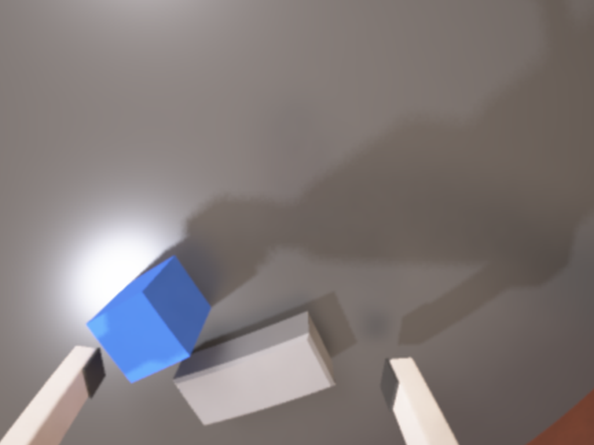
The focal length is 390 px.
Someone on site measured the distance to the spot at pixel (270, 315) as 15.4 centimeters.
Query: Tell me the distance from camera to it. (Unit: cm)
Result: The depth is 15.4 centimeters.
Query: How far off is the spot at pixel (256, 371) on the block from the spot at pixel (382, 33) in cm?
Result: I get 13.2 centimeters.
